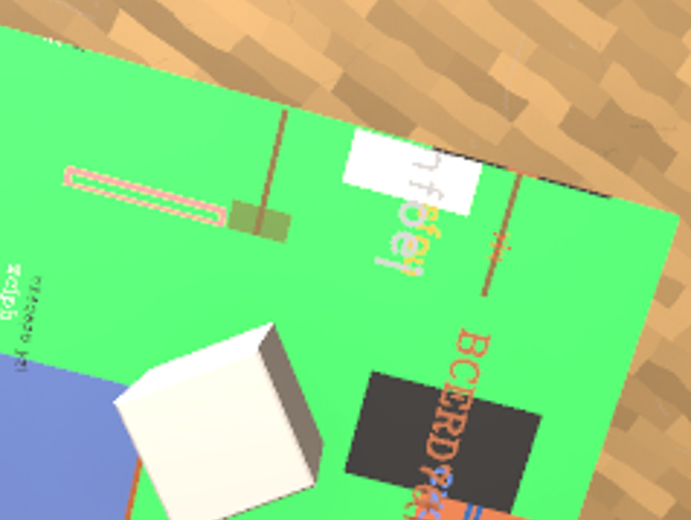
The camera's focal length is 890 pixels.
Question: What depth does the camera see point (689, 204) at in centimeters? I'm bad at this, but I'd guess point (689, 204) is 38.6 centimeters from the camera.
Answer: 28 centimeters.

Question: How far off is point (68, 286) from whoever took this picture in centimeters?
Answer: 26.3 centimeters.

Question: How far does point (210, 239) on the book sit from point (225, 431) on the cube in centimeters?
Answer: 6.1 centimeters.

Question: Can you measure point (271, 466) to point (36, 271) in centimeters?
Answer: 9.3 centimeters.

